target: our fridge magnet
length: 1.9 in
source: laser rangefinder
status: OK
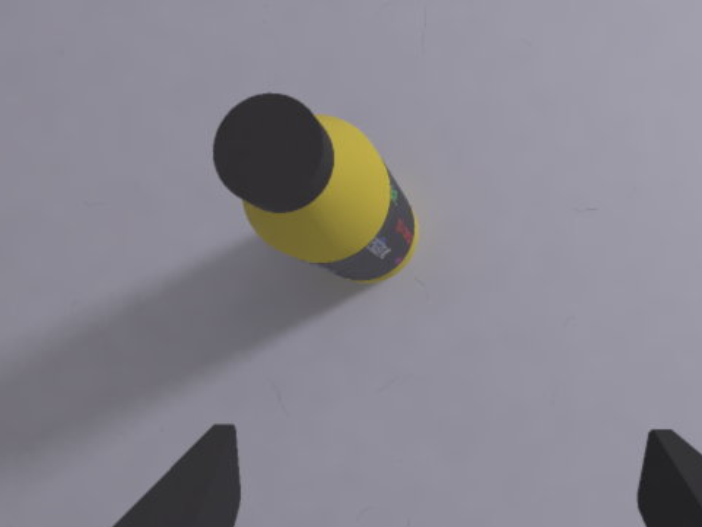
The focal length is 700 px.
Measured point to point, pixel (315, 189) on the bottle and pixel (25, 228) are 9.2 in apart.
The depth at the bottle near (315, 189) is 7.4 in.
